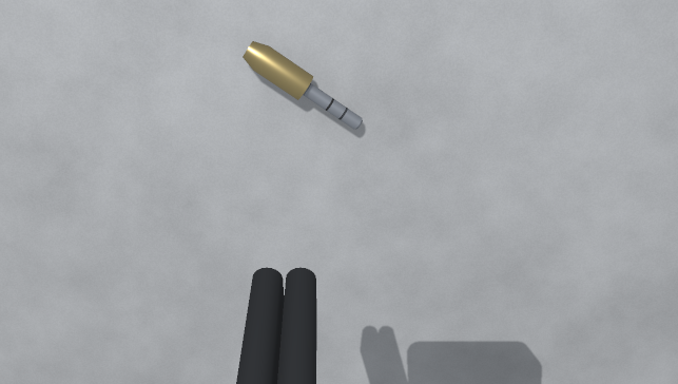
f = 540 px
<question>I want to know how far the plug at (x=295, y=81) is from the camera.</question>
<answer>approximately 23 centimeters</answer>
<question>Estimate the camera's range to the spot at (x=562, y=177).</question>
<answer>approximately 26.8 centimeters</answer>
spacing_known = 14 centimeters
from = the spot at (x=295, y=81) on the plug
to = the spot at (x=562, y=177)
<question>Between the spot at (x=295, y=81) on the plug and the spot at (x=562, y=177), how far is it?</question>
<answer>14 centimeters</answer>
